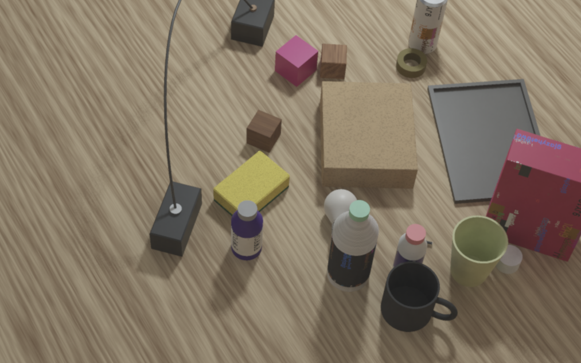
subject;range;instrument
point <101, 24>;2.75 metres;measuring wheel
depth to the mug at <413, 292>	2.37 metres.
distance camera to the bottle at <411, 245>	2.29 metres.
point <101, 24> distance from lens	2.75 metres.
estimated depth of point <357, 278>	2.33 metres.
